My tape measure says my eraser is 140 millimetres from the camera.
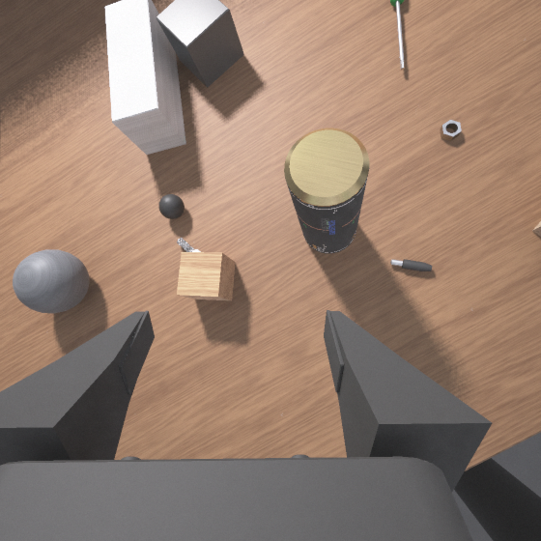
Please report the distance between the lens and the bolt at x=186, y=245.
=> Approx. 349 millimetres
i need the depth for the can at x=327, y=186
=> Approx. 200 millimetres
